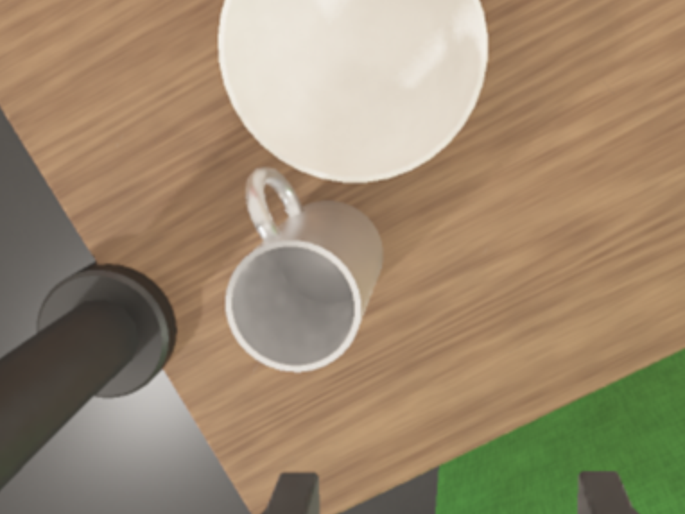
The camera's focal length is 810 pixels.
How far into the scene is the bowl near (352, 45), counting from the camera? around 50.8 cm
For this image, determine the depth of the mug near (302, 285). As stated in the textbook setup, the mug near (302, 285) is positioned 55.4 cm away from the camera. 55.4 cm
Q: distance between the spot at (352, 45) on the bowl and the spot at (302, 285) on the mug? around 16.3 cm
